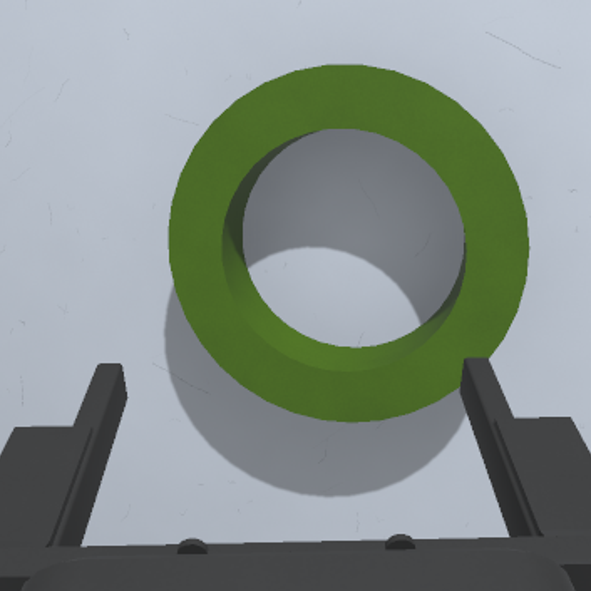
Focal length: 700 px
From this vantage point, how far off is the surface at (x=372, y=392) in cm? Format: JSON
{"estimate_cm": 22.4}
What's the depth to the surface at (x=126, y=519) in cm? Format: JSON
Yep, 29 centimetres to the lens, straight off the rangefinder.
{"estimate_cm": 29}
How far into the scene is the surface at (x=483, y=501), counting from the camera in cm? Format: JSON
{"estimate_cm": 25.5}
